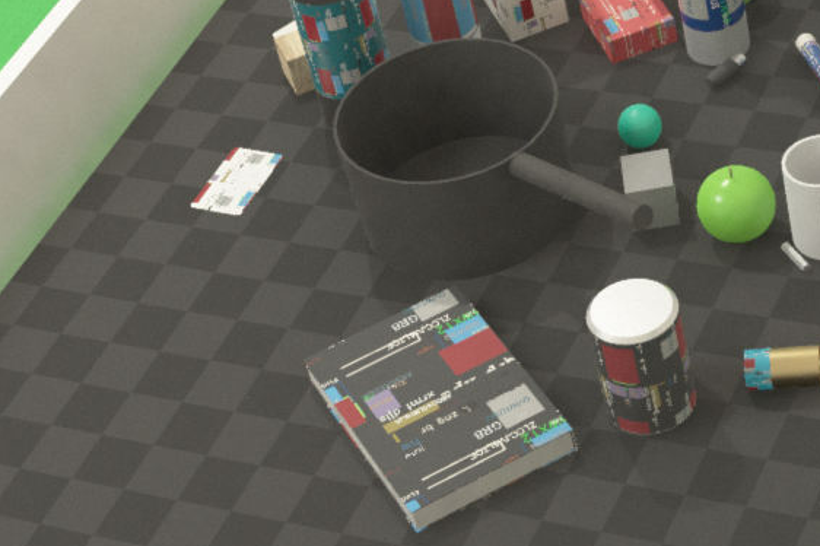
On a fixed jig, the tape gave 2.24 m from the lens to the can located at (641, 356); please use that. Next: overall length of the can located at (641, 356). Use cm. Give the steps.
Distance from the camera = 224.0 cm, as given
Edge pixels: (626, 281), (656, 433)
Size in pixels = √((656 − 626)² + (433 − 281)²) = 155 px
Focal length ≈ 2670 px
Real size = distance from the camera × size in pixels / focal length = 224.0 × 155 / 2670 = 13.0 cm
